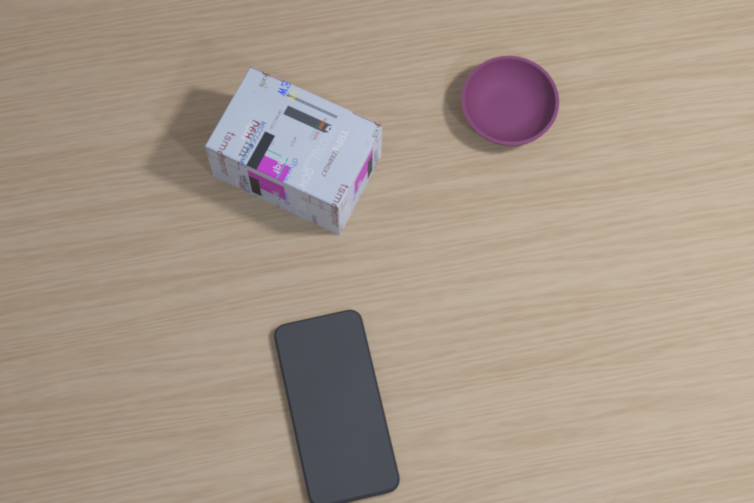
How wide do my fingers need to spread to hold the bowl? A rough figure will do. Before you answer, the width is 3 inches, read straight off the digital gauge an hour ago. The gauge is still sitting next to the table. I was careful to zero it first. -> 3 inches
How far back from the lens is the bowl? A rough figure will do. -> about 43 inches
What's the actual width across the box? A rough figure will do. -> about 5 inches
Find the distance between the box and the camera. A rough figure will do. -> about 40 inches
